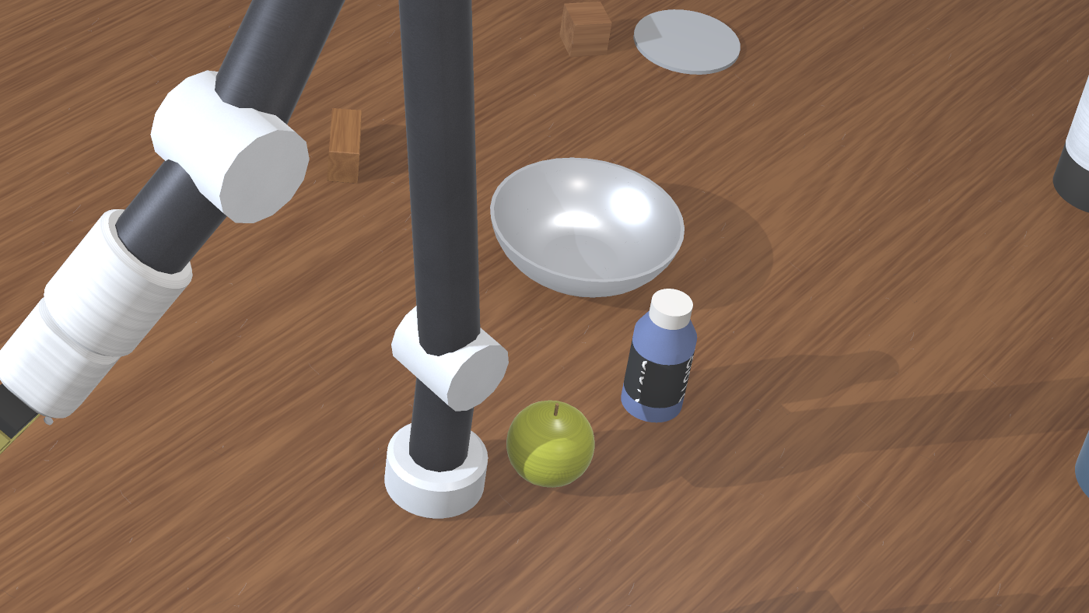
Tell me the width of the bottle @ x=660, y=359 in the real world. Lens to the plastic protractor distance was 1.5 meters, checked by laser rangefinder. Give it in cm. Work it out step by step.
Distance from the camera ≈ 153.0 cm
Opposite edges: (630, 348), (691, 362)
Size in the image = sqrt((691 - 630)^2 + (362 - 348)^2) = 63 px
Focal length ≈ 2110 px
Physical size = distance from the camera * size in the image / focal length = 153.0 * 63 / 2110 = 4.6 cm
